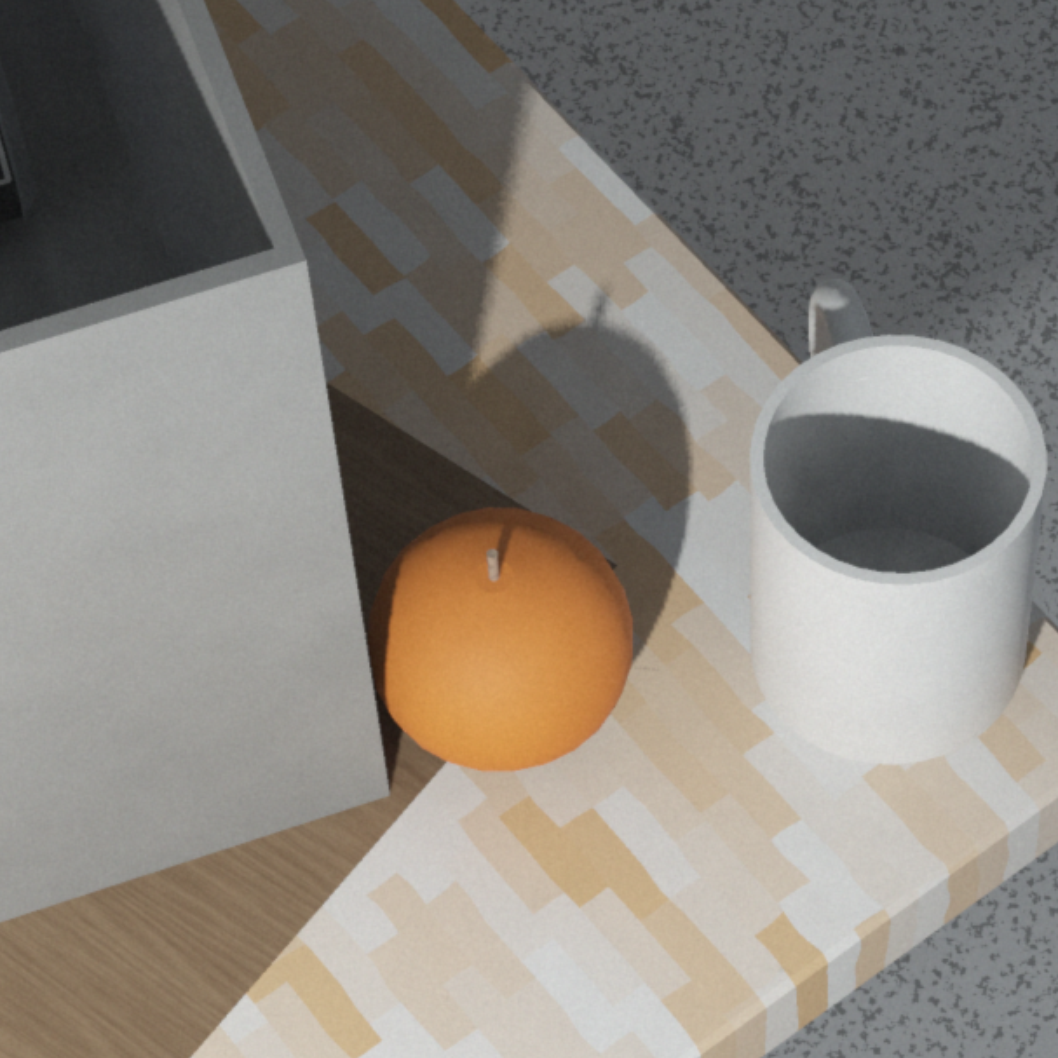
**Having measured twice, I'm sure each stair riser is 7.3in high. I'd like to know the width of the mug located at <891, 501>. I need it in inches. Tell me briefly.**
Edge to edge, the mug located at <891, 501> spans 2.6in.

